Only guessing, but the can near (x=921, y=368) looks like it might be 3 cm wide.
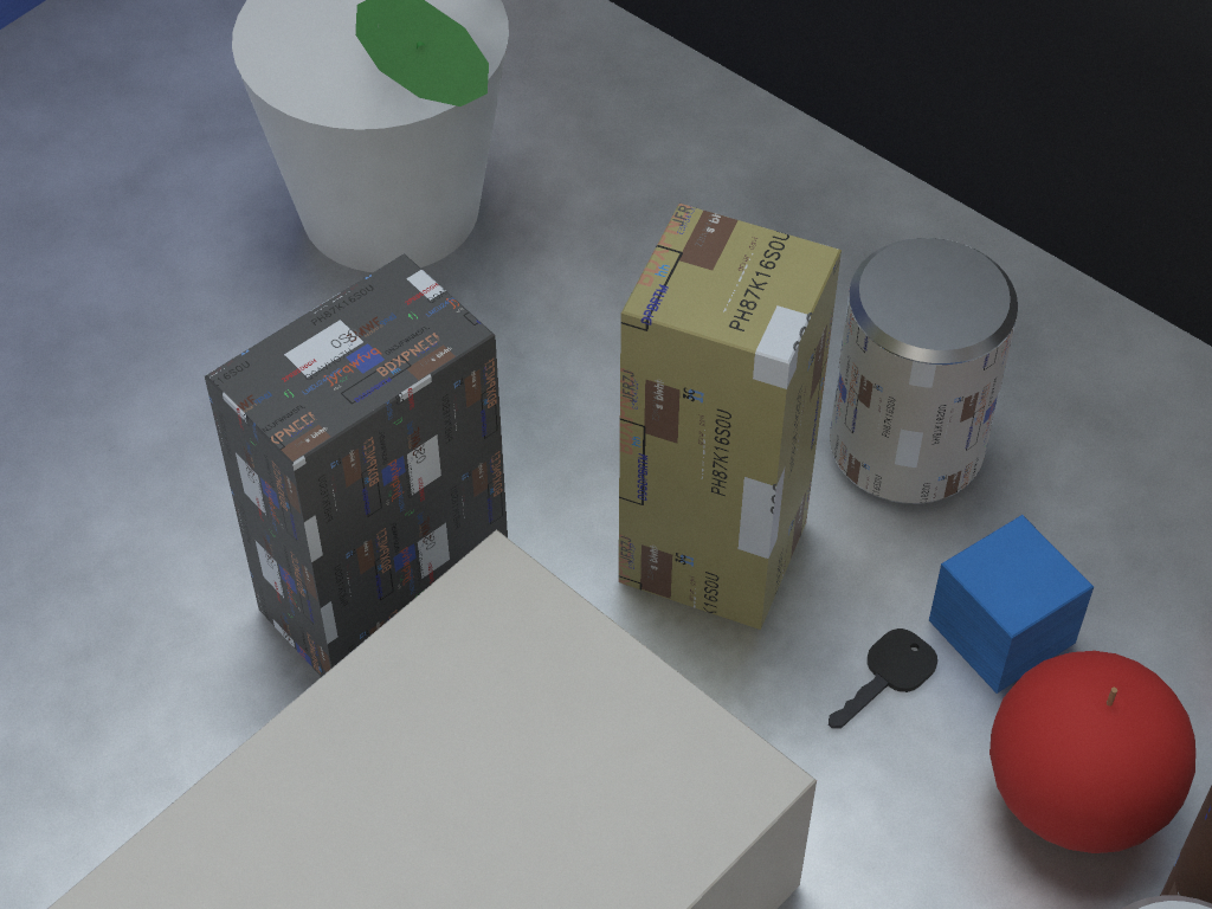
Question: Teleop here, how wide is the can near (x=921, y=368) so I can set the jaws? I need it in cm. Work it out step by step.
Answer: Distance from the camera ≈ 94.5 cm
Endpoints: (840, 357), (1000, 384)
Size in pixels = √((1000 - 840)² + (384 - 357)²) = 162 px
Focal length ≈ 2120 px
Actual size = distance from the camera · size in pixels / focal length = 94.5 · 162 / 2120 = 7.2 cm
